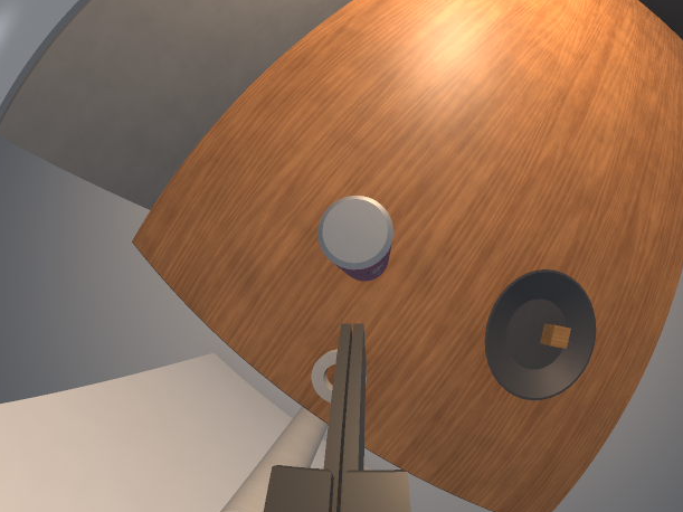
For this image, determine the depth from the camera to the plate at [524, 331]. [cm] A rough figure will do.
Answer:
roughly 30 cm
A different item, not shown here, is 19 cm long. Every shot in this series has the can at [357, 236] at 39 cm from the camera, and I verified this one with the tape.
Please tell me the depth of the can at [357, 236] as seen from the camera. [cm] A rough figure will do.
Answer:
39 cm
